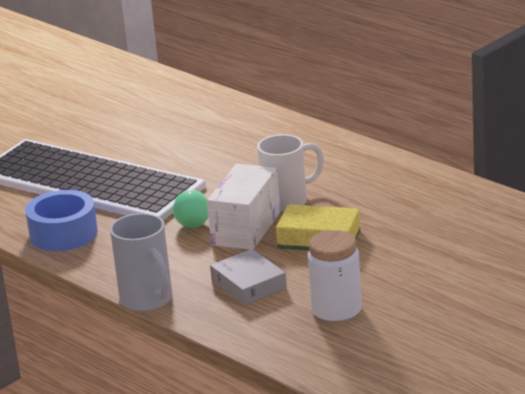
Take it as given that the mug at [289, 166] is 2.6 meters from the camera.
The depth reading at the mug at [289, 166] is 2.6 meters.
